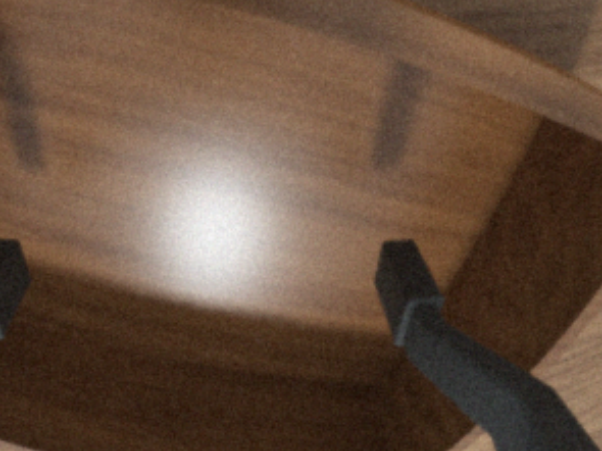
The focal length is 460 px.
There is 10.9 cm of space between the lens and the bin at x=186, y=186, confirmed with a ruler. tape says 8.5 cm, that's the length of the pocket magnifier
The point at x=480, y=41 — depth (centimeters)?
~5.2 cm

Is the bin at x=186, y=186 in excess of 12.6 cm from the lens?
No

